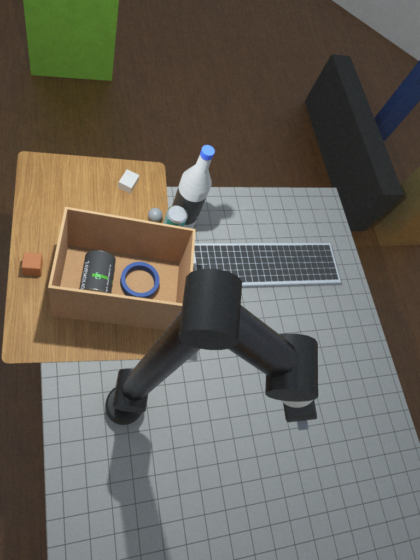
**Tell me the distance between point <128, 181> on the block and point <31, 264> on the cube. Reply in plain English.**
I get 14 inches.

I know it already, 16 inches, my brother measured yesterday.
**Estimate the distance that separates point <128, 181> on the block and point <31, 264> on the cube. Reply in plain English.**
You said it's 16 inches.

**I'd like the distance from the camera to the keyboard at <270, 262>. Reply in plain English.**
That's 58.9 inches.

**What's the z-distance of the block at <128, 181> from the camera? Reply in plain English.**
The depth is 57.7 inches.

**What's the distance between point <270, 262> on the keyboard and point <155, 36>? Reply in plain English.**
Straight line: 87.5 inches.

